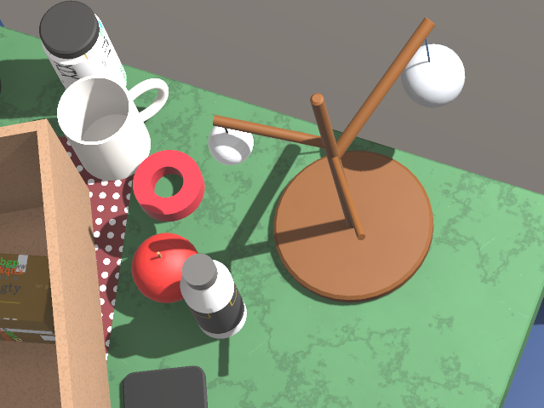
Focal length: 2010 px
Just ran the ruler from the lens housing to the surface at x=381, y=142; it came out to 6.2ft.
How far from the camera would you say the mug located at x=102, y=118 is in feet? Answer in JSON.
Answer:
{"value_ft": 5.2}
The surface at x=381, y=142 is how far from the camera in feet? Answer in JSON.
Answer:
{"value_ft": 6.2}
